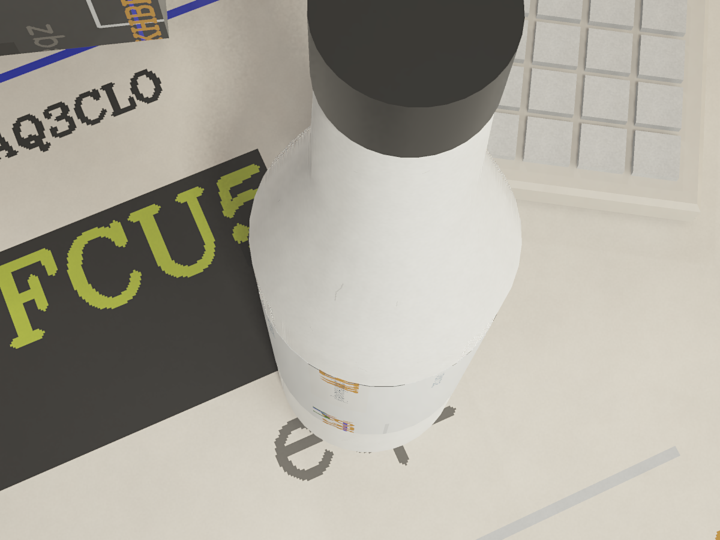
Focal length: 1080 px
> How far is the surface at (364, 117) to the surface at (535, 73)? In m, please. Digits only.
0.246
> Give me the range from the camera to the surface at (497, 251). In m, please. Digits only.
0.218
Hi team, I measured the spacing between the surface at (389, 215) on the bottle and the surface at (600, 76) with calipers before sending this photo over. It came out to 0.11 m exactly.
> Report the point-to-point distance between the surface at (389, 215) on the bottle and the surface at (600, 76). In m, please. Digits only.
0.11
